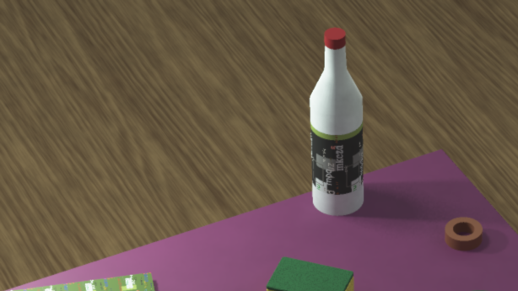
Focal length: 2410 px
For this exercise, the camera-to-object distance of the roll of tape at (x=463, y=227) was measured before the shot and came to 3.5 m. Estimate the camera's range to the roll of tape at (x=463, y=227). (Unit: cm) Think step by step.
Distance from the camera = 350.0 cm (given)
Answer: 350.0 cm
